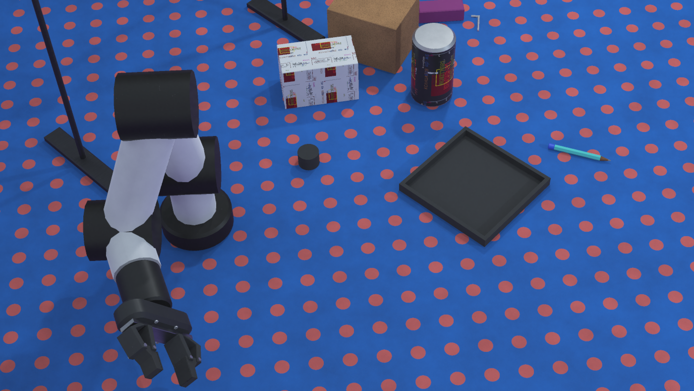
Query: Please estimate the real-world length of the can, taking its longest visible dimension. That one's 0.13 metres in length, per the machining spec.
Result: 0.13 metres
